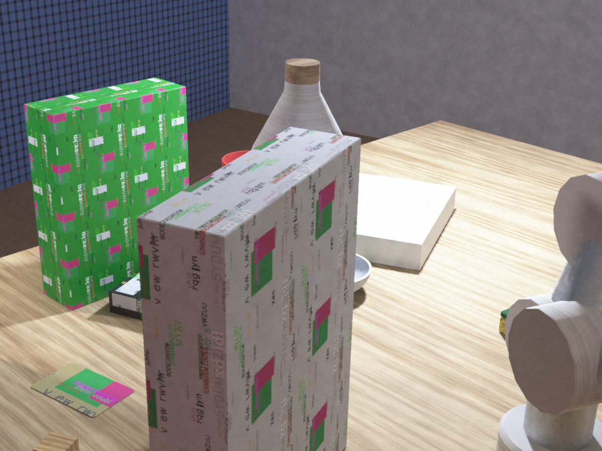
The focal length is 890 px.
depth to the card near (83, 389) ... 0.853 metres
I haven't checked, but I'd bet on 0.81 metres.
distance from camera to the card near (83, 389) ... 0.853 metres
